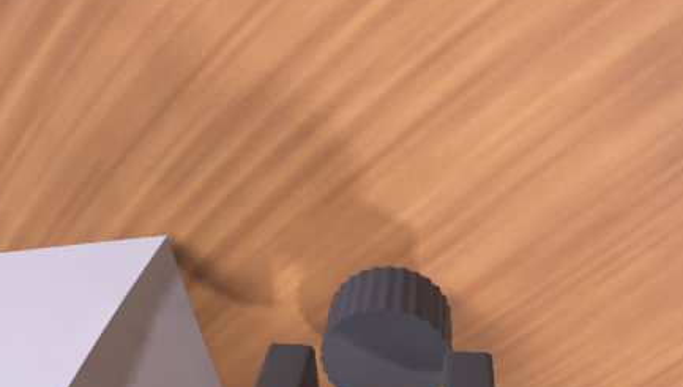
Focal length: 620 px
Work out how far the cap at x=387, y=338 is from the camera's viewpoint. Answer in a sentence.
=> It's roughly 12.8 centimeters from the lens.
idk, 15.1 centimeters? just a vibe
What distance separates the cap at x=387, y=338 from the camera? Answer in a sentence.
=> I'd estimate 12.8 centimeters.
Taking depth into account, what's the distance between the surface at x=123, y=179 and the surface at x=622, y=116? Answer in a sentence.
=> They're about 10.9 centimeters apart.
